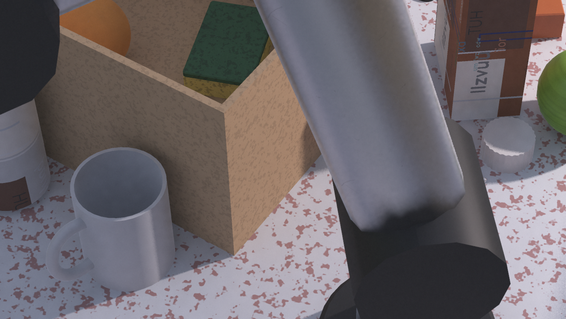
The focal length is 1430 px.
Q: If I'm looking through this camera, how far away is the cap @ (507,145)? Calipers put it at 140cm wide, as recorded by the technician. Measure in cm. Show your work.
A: 140cm can't be right, so I'll go by the picture.
Actual size ≈ 4.4 cm
Edge pixels: (481, 141), (533, 148)
Size in the image = √((533 − 481)² + (148 − 141)²) = 52 px
Distance = focal length × actual size / size in the image = 1430 × 4.4 / 52 = 121.0 cm
